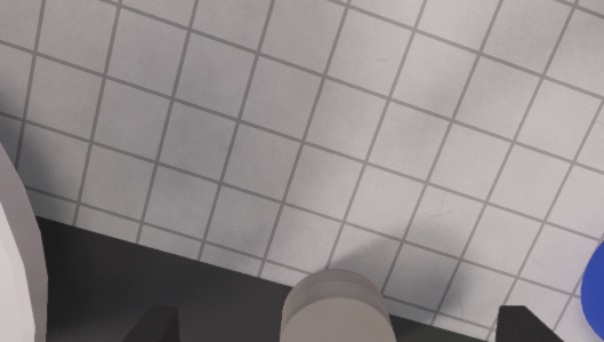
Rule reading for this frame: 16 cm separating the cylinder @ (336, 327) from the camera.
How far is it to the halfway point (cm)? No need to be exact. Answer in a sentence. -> Going by the figure you gave, it's 8 cm.
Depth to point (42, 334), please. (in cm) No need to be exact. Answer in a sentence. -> The depth is 13 cm.
